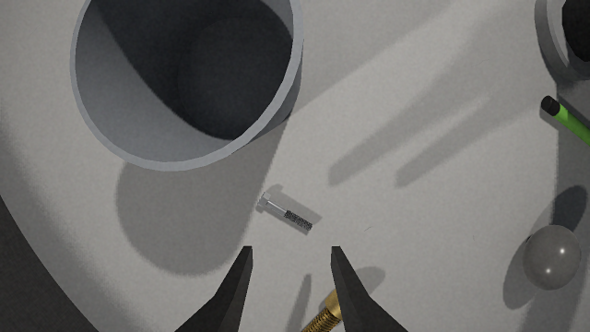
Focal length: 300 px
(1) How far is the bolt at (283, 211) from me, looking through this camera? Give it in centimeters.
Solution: 19.8 cm
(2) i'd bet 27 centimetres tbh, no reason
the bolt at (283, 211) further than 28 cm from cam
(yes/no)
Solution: no
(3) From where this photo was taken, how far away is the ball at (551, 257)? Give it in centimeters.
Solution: 16.5 cm
